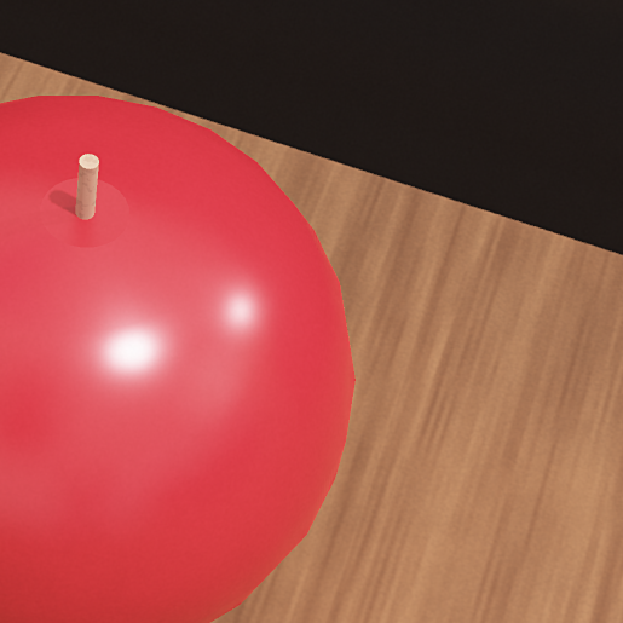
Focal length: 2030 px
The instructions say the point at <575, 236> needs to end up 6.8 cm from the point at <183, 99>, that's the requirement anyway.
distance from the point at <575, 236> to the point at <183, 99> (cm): 8.8
